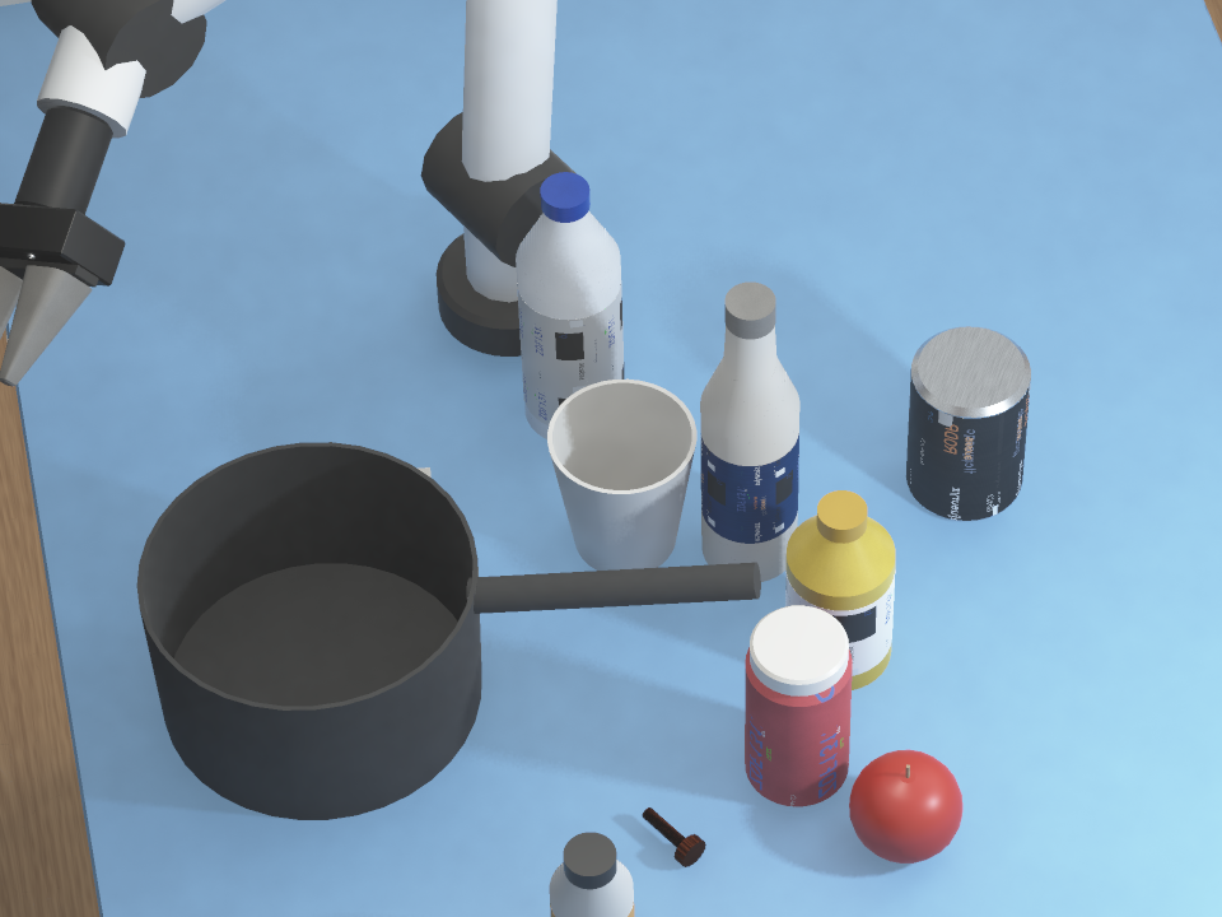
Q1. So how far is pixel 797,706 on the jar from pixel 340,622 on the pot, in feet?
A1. 1.1

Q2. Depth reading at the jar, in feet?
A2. 8.1

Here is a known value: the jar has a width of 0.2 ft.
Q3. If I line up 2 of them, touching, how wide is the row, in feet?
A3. 0.4

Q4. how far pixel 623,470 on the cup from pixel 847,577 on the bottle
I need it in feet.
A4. 0.7

